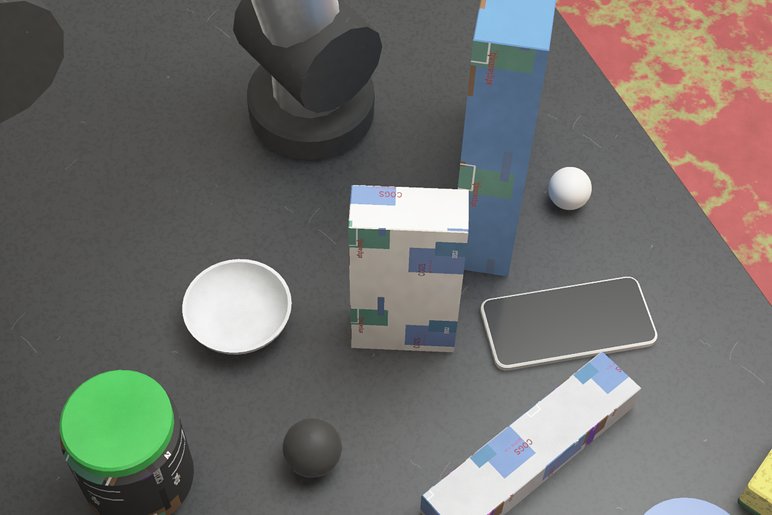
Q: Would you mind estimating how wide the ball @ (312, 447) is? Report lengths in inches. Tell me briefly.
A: About 1.8 in across.
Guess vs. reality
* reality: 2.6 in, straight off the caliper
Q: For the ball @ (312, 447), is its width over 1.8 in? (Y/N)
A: Y
